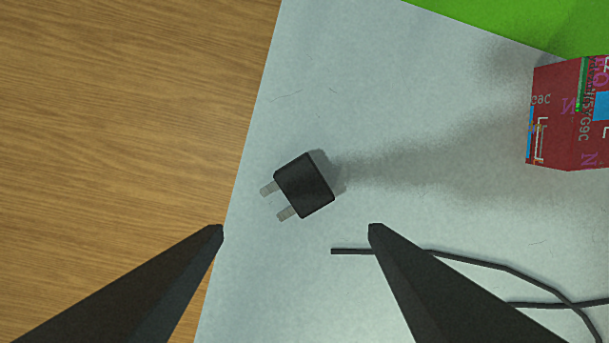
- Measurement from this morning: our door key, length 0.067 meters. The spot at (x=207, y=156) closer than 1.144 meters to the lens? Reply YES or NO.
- YES
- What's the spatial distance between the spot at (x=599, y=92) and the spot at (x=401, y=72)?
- Straight-line distance, the spot at (x=599, y=92) to the spot at (x=401, y=72): 0.109 meters.
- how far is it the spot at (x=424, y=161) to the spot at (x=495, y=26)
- Going straight from the spot at (x=424, y=161) to the spot at (x=495, y=26) covers 0.098 meters.
